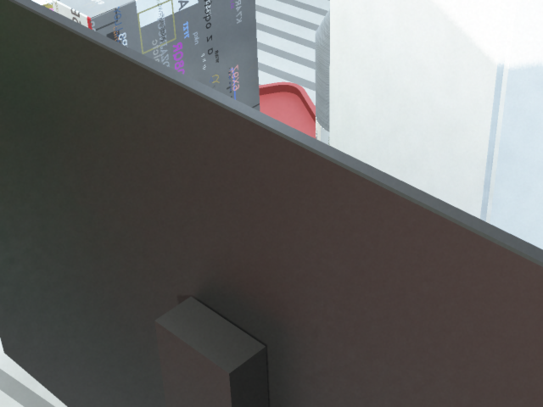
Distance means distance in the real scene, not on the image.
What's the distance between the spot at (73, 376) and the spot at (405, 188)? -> 39.9 cm
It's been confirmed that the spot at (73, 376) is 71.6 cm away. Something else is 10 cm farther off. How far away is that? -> 81.6 cm
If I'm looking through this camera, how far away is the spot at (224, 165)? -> 46.2 cm
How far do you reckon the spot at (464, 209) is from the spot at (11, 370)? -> 49.7 cm
